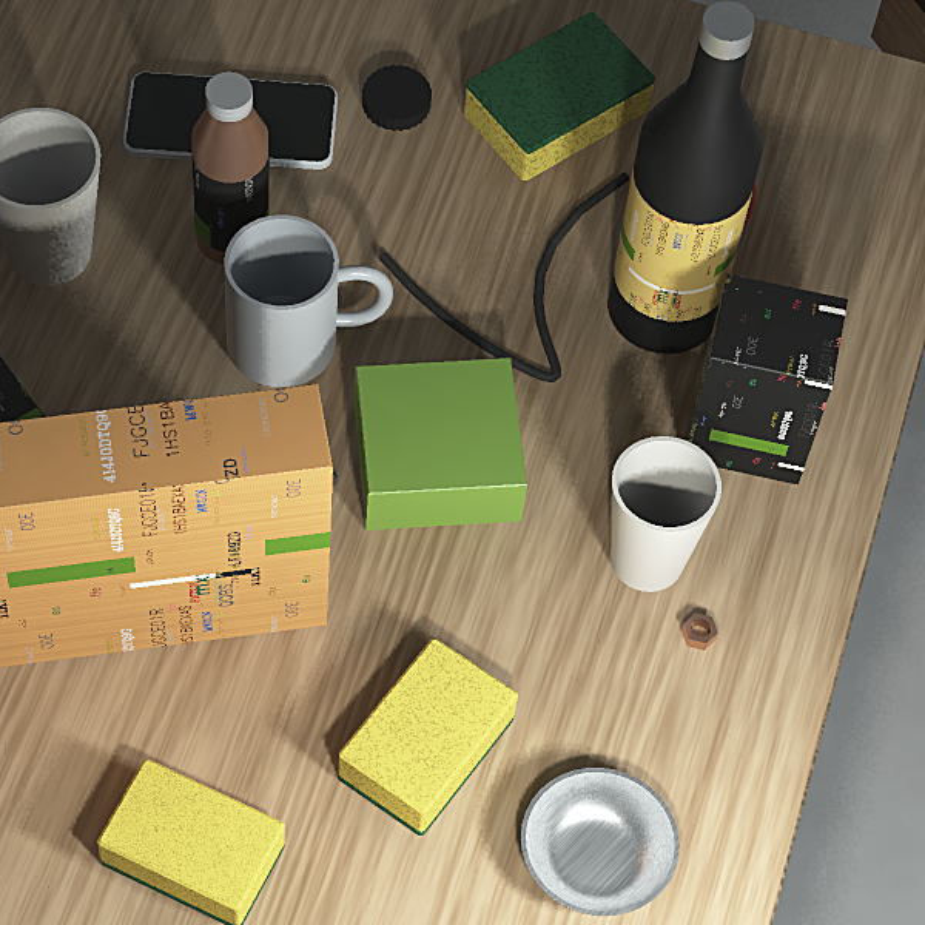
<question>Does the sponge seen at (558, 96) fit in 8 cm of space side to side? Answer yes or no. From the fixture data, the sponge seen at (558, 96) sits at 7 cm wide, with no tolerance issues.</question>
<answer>Yes.</answer>
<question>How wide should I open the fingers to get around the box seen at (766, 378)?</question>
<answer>7 cm.</answer>
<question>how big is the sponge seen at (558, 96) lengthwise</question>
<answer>10 cm.</answer>
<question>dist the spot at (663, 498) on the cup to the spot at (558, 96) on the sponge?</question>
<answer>28 cm.</answer>
